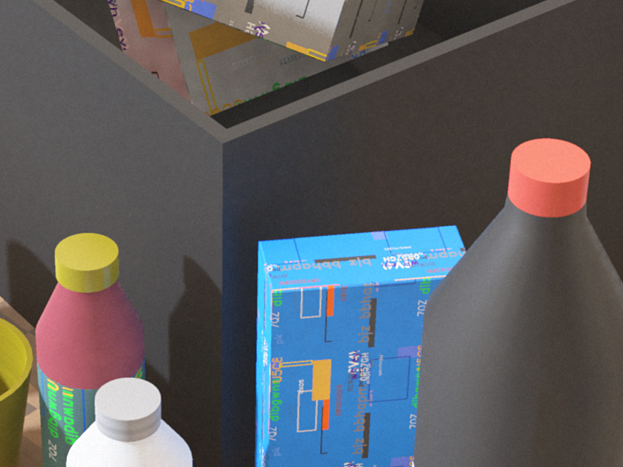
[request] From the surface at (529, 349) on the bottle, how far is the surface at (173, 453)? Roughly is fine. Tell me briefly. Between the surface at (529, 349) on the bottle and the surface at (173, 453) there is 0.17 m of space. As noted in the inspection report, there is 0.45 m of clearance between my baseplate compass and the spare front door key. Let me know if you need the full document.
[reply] 0.17 m
